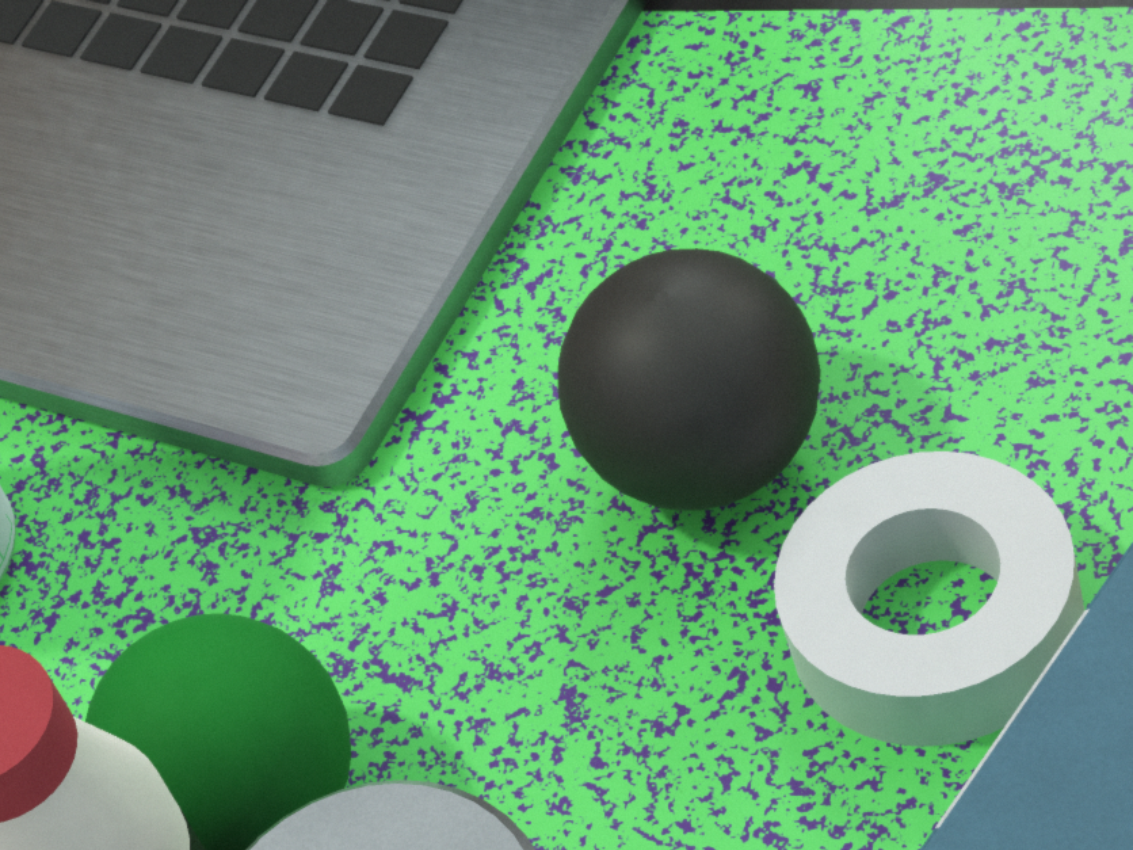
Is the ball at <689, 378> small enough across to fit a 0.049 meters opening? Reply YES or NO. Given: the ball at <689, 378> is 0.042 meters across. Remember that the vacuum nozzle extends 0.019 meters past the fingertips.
YES.

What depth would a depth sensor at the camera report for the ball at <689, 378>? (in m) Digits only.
0.543

